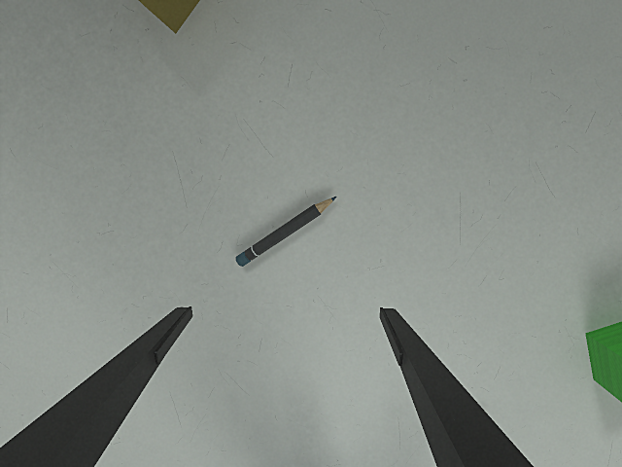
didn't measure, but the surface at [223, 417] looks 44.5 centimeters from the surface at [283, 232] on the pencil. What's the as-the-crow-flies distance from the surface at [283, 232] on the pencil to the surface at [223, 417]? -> 19.7 centimeters.
